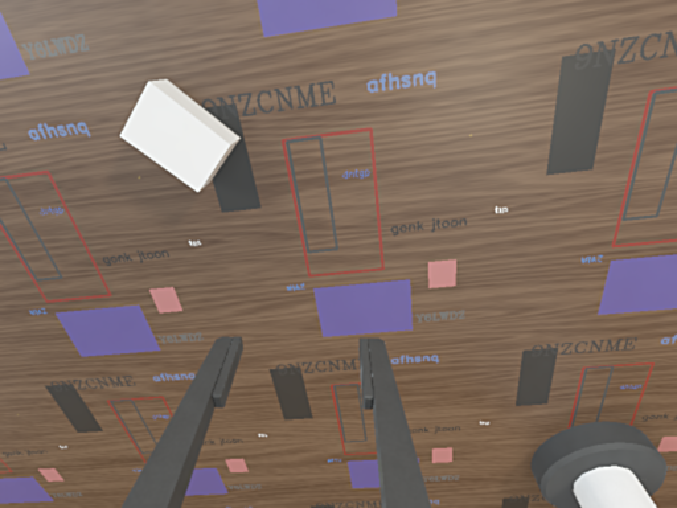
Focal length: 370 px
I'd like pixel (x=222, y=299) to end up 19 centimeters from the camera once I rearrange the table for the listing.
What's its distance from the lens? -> About 23.2 centimeters from the camera.
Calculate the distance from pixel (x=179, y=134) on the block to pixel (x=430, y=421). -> They're about 25.8 centimeters apart.
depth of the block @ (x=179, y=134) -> I'd estimate 16.8 centimeters.
